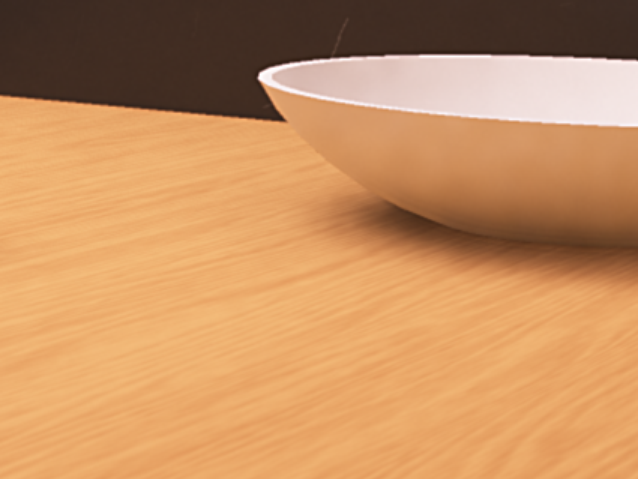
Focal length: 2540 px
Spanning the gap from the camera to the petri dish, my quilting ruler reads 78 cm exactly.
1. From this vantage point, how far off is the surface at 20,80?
86 cm.
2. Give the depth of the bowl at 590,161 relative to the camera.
55 cm.
